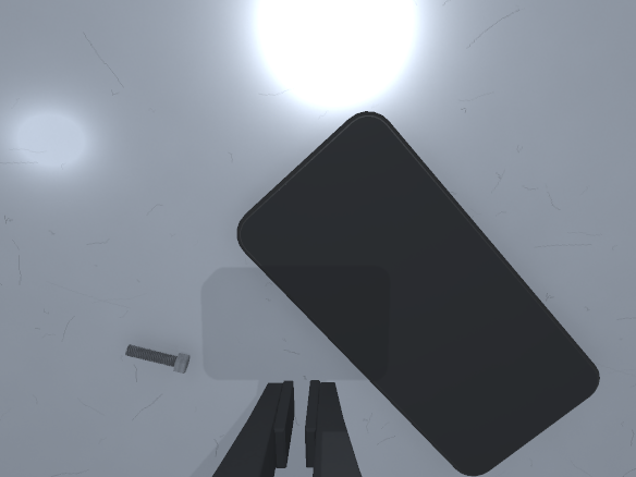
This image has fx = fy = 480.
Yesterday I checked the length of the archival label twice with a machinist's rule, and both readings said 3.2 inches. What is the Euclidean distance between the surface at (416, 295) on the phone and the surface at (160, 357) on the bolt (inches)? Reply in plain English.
In the real scene, the surface at (416, 295) on the phone and the surface at (160, 357) on the bolt are separated by 4.4 inches, point to point.
